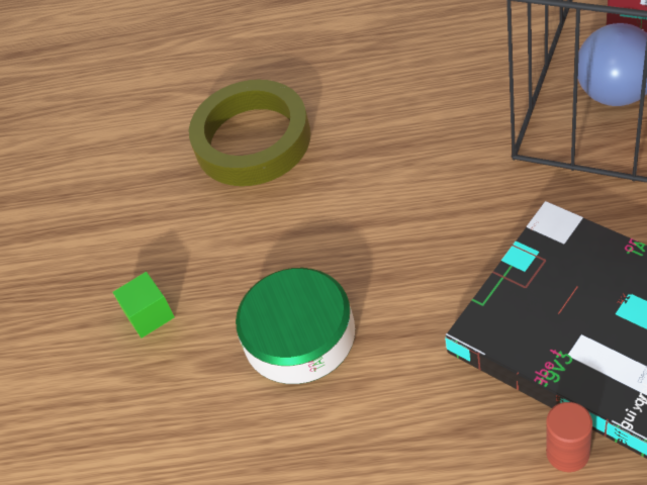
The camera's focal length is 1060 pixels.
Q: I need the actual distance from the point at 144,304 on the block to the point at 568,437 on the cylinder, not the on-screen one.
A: About 32.9 centimetres.
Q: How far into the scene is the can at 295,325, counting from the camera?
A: About 76.2 centimetres.
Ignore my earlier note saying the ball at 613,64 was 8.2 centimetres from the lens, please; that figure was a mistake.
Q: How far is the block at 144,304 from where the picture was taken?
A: About 80.2 centimetres.
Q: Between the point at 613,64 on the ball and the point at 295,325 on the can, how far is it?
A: About 32.8 centimetres.
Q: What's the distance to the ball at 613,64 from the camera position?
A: About 83.6 centimetres.
